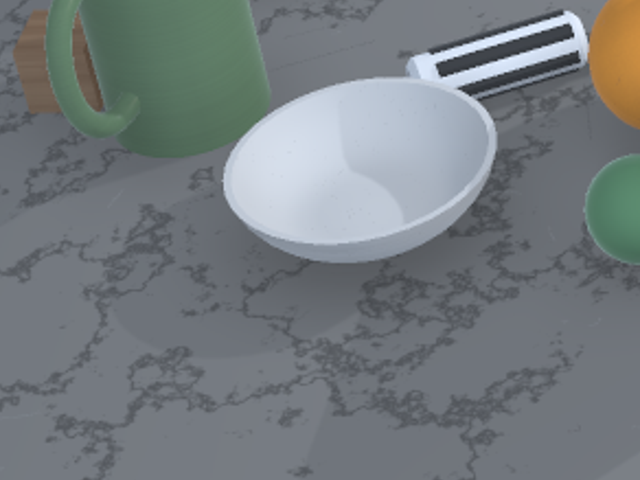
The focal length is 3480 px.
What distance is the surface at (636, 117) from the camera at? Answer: 1.29 metres
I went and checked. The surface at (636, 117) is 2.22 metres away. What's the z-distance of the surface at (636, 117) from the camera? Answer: 2.22 metres
